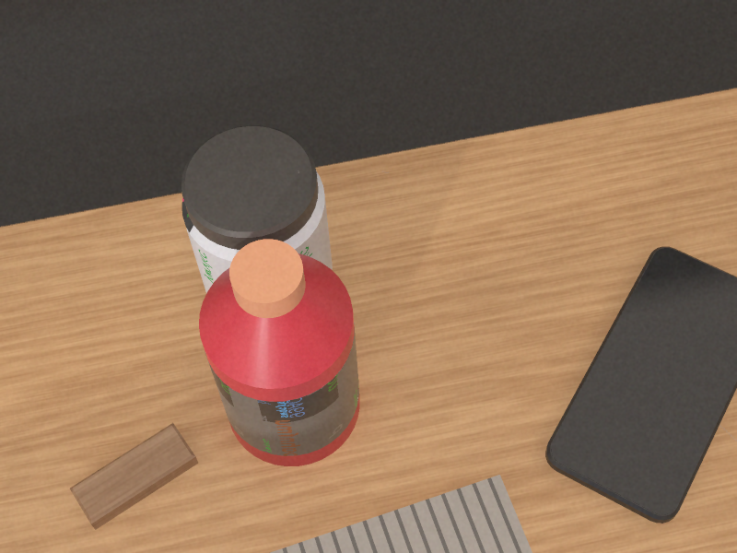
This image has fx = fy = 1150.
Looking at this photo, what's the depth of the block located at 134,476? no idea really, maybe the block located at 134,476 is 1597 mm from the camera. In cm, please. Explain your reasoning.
True size ~ 2.4 cm
Edges: (121, 455), (147, 496)
Apparent size = sqrt((147 - 121)**2 + (496 - 455)**2) = 49 px
Distance = focal length * true size / apparent size = 1150 * 2.4 / 49 = 56.3 cm
